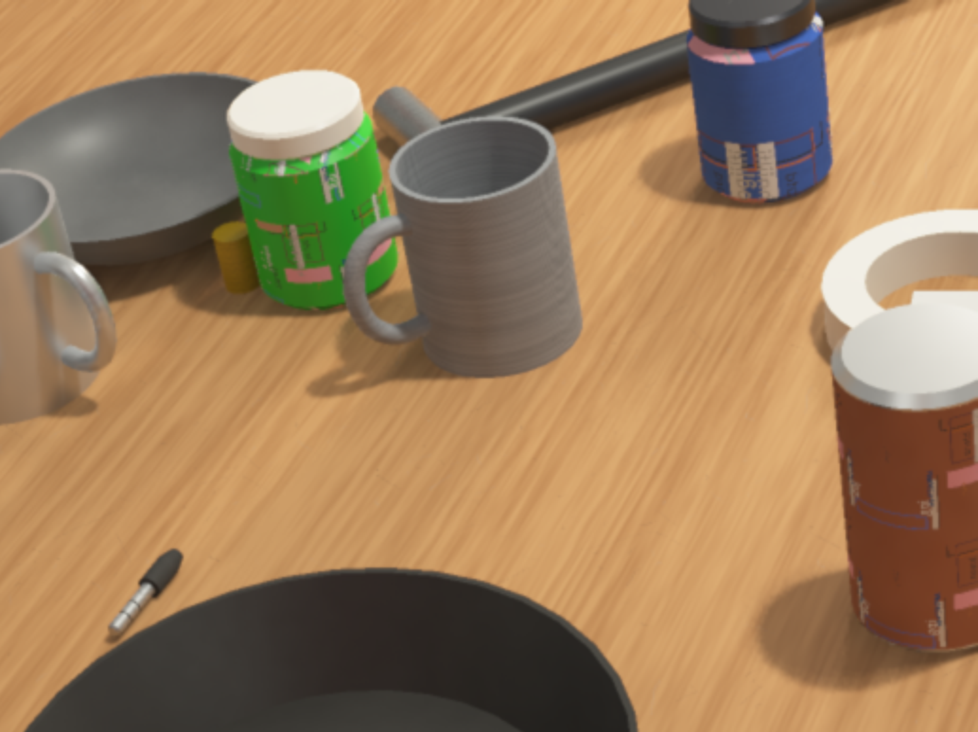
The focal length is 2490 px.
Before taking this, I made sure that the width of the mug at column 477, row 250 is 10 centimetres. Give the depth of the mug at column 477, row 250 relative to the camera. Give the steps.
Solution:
True span = 10.0 cm (as stated)
Edges: (344, 269), (568, 235)
Apparent span = sqrt((568 - 344)**2 + (269 - 235)**2) = 227 px
Depth = focal length * true span / apparent span = 2490 * 10.0 / 227 = 109.7 cm
